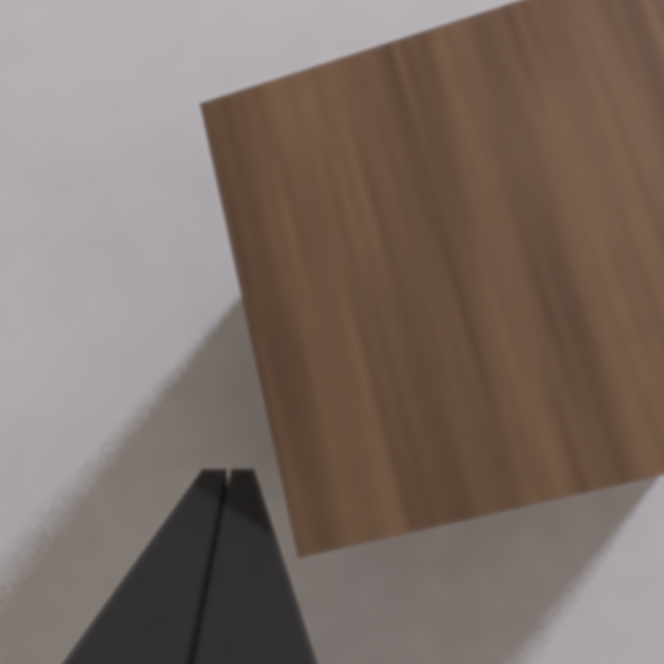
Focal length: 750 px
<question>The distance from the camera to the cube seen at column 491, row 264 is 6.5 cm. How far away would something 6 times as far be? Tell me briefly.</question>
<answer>Going by the figure you gave, it's 39 cm.</answer>
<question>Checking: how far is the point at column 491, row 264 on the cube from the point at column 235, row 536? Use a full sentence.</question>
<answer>Going straight from the point at column 491, row 264 on the cube to the point at column 235, row 536 covers 3.2 cm.</answer>
